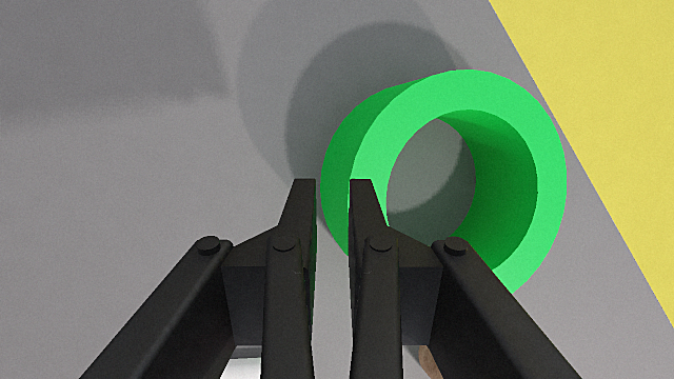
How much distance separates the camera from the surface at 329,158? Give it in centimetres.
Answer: 19.8 cm
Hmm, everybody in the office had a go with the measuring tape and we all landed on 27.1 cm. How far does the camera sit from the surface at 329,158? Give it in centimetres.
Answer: 27.1 cm
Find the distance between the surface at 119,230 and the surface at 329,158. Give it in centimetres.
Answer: 14 cm
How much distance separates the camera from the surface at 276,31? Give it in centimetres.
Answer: 26.3 cm
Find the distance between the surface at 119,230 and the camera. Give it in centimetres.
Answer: 25.3 cm
